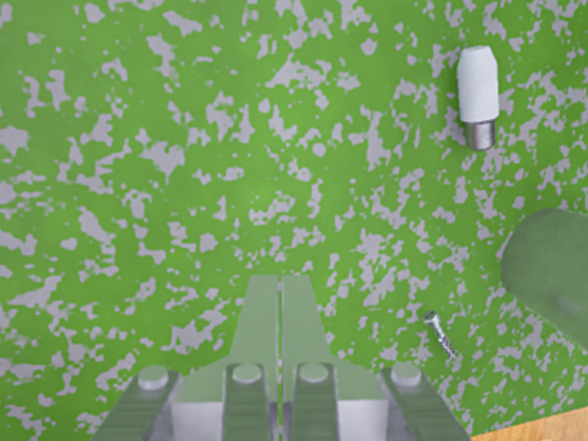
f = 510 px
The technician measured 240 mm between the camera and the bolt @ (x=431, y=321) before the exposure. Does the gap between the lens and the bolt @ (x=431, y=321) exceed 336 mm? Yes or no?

no

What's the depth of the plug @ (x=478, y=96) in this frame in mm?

203 mm.

